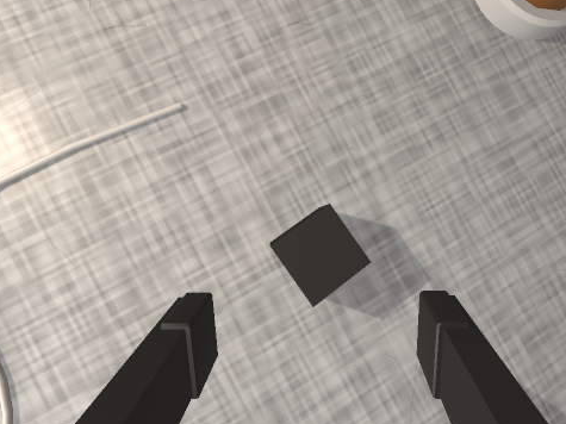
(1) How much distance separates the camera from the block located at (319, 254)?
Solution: About 175 mm
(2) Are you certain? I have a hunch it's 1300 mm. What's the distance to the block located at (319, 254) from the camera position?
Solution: About 175 mm
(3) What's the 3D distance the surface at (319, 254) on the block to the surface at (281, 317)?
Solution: About 58 mm
